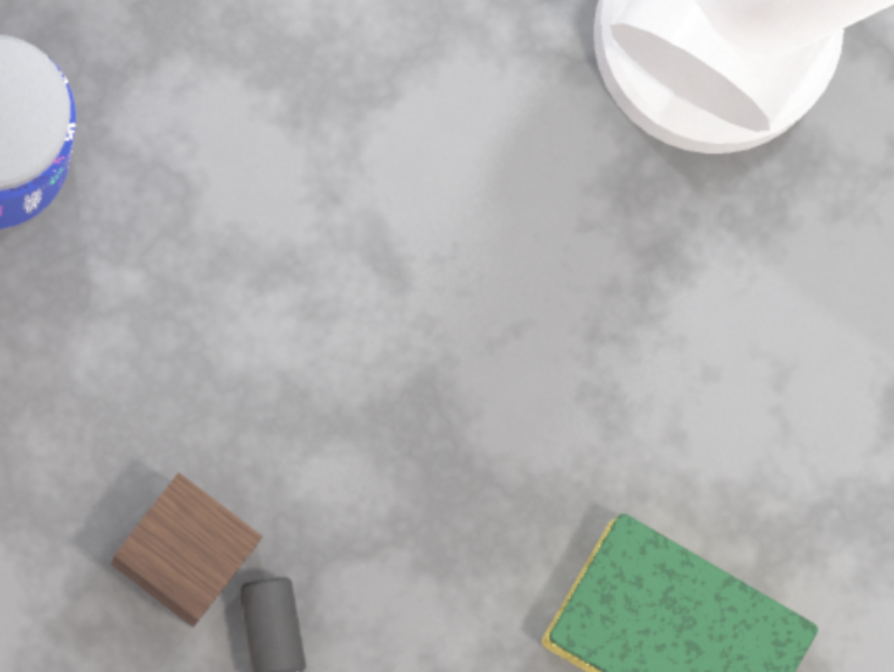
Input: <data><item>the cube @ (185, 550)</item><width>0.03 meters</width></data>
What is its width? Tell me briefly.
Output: That's given as 0.03 meters.
